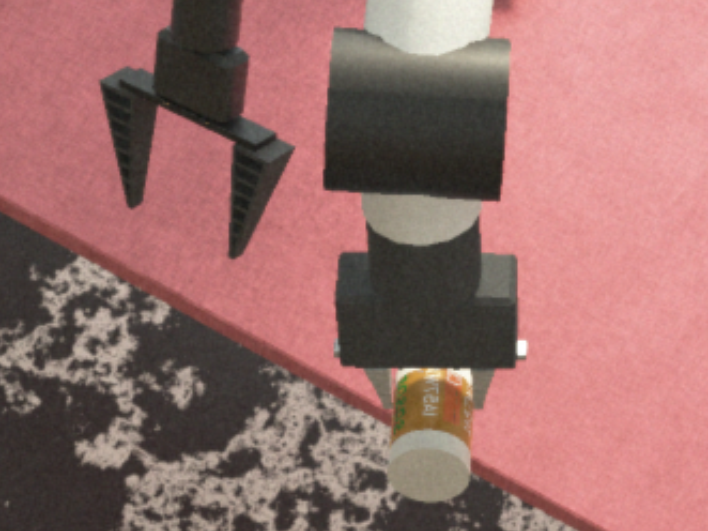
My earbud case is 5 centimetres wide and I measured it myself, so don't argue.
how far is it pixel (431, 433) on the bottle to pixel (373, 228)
16 centimetres.
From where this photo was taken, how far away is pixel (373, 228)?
186 centimetres.
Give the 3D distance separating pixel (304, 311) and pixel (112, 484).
80 centimetres.
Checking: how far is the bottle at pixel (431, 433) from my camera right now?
195 centimetres.
